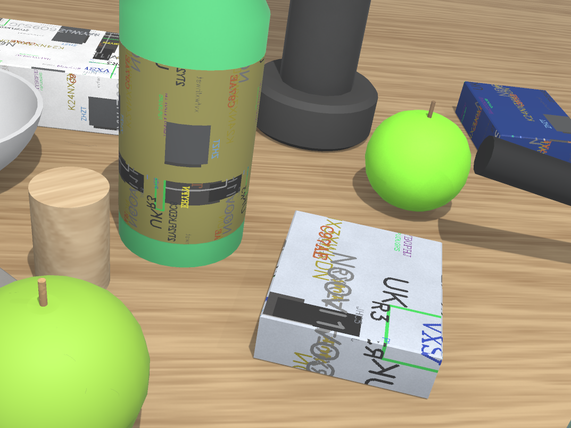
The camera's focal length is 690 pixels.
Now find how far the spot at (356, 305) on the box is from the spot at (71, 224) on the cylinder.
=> 130 mm
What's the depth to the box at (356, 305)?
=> 309 mm
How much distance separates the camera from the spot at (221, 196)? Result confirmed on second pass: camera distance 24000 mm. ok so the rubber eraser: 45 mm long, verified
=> I think there's been a mix-up: it looks like 340 mm, not 24000 mm.
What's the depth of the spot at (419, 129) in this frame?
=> 400 mm
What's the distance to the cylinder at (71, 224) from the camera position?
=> 299 mm
